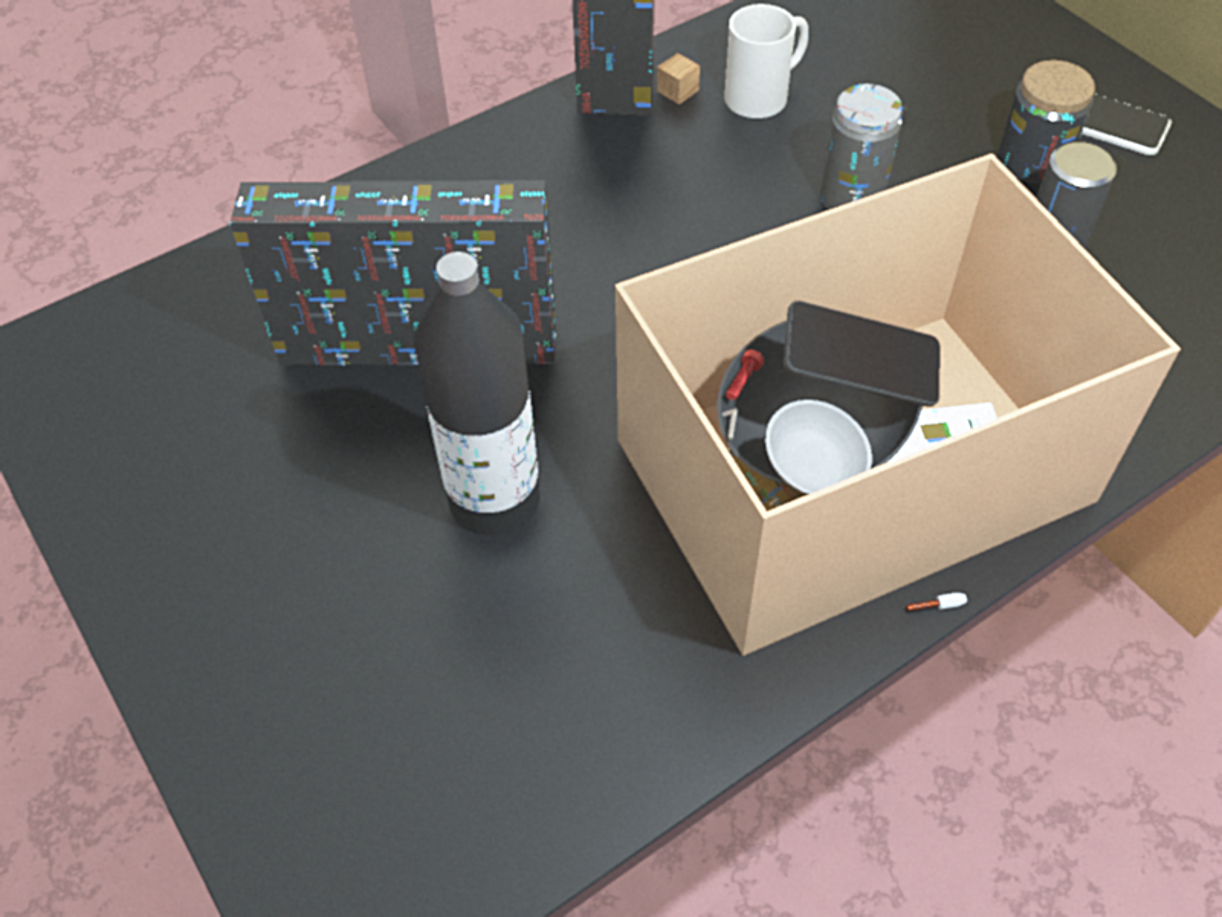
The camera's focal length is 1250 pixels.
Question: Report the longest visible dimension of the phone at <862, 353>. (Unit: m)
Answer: 0.141

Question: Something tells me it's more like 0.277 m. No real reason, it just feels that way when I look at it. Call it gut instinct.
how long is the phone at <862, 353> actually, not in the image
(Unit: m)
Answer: 0.141

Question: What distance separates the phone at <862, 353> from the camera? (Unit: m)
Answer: 1.049

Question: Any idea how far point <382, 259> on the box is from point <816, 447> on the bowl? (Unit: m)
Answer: 0.441

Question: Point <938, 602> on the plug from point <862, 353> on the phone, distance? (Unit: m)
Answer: 0.239

